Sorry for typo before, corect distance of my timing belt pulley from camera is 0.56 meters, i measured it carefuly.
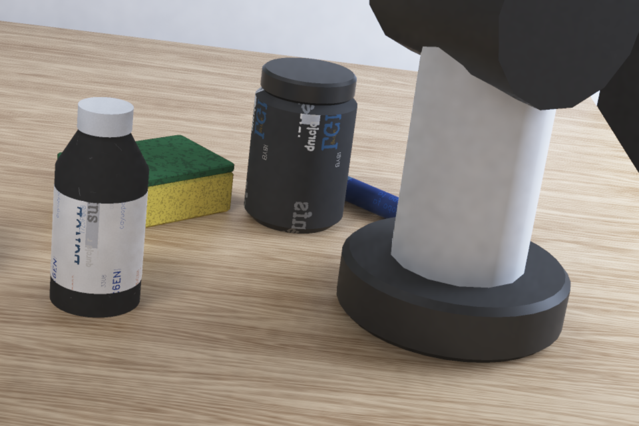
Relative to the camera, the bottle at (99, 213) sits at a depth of 0.68 meters.
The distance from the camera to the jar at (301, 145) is 0.82 meters.
